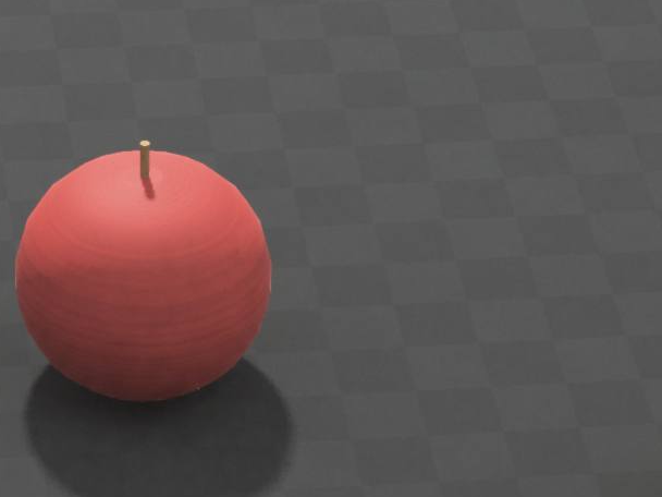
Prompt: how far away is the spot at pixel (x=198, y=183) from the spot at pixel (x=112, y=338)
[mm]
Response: 47

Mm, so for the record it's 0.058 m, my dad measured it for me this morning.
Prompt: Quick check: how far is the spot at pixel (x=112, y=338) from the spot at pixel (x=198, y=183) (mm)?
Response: 58

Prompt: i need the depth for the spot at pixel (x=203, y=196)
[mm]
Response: 1408

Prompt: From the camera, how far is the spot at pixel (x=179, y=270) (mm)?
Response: 1392

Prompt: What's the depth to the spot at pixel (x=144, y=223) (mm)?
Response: 1395

